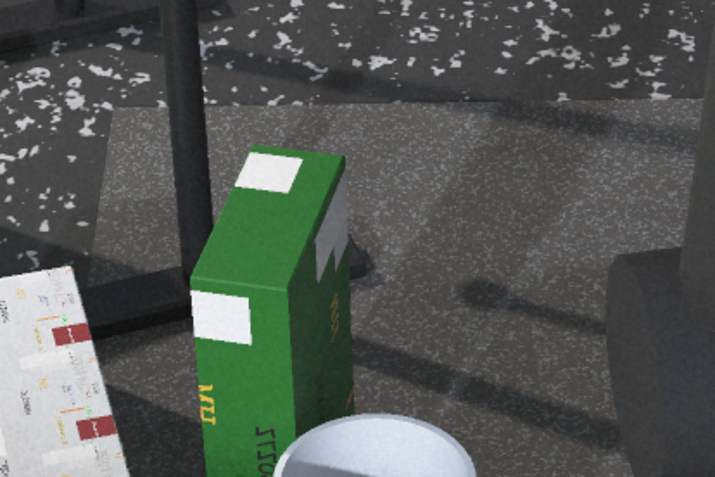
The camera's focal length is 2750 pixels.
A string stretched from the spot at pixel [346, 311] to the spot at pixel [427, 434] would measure 89 millimetres.
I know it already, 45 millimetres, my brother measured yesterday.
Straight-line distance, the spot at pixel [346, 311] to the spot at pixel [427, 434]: 45 millimetres.
